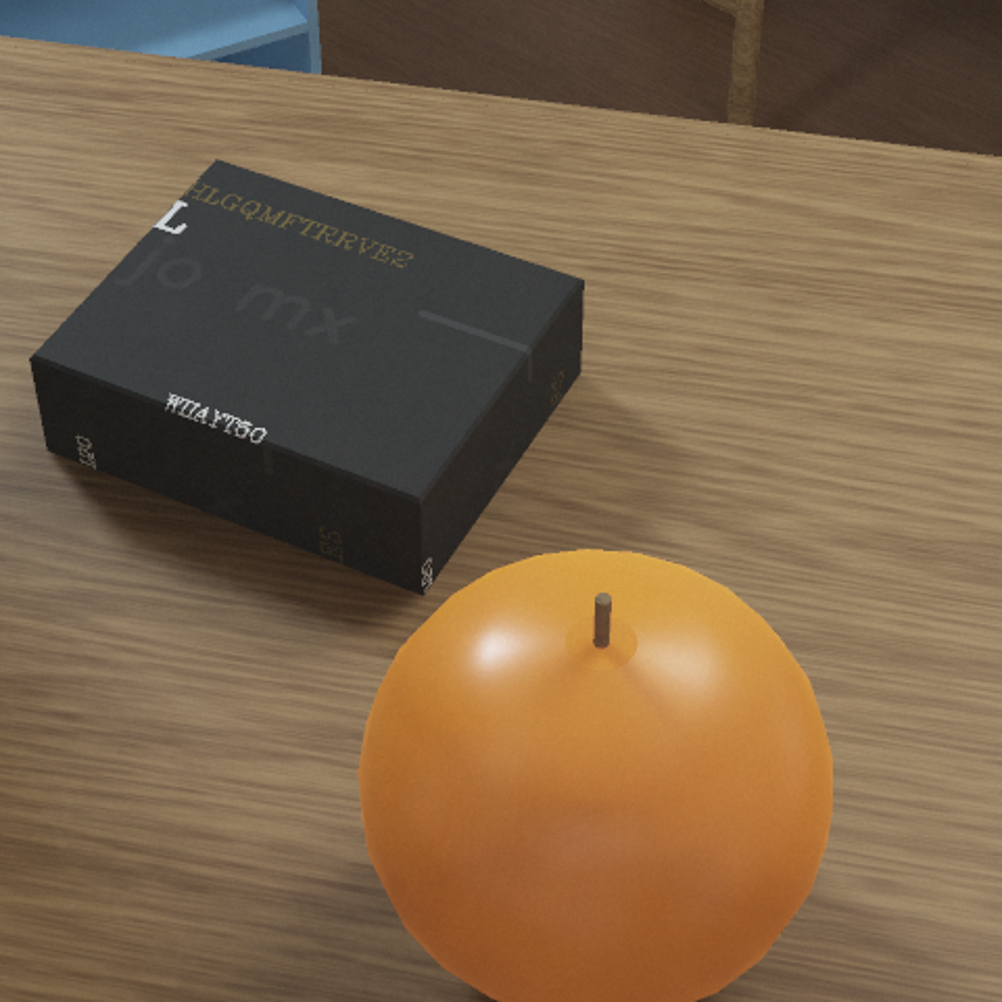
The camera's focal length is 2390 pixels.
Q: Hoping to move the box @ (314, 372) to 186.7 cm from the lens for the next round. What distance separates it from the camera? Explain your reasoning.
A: Physical size ≈ 9.4 cm
Opposite edges: (101, 283), (526, 447)
Size in the image = √((526 − 101)² + (447 − 283)²) = 456 px
Depth = focal length × physical size / size in the image = 2390 × 9.4 / 456 = 49.3 cm
